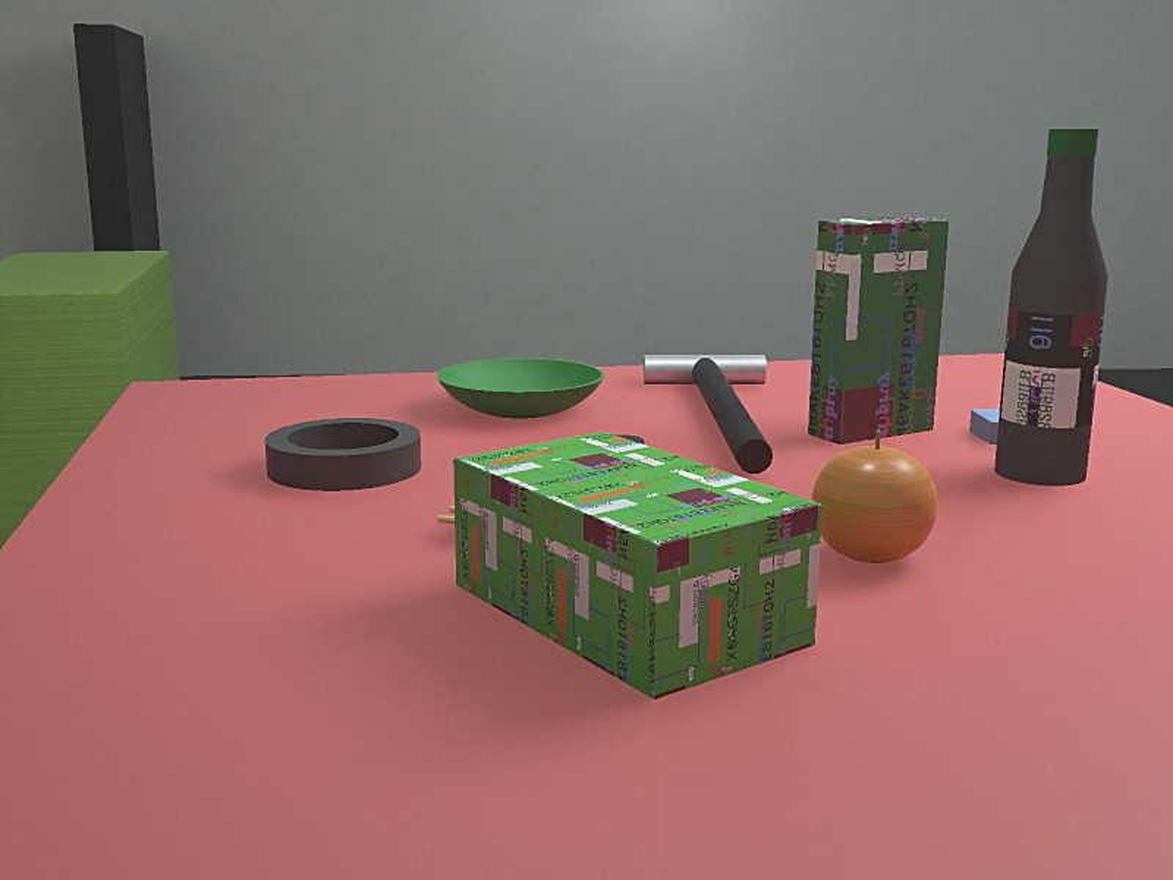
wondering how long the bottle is Maybe 231 mm.
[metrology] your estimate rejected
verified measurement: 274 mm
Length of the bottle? 274 mm.
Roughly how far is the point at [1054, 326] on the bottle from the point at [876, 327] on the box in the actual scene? I get 176 mm.
